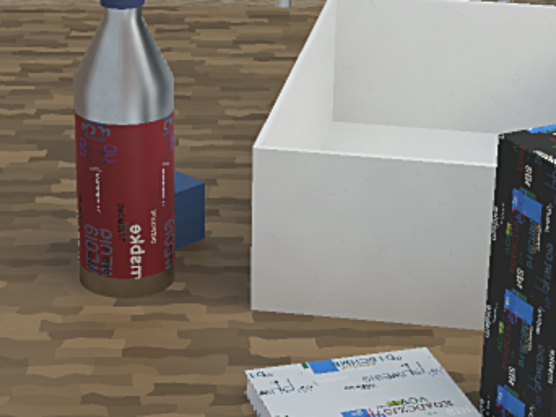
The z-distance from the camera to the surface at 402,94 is 153.7 cm.
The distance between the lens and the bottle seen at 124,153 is 118.8 cm.
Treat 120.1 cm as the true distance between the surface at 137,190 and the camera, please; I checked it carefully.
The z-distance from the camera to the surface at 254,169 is 117.7 cm.
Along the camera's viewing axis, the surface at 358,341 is 117.7 cm out.
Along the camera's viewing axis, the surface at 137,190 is 120.1 cm out.
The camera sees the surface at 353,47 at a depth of 152.8 cm.
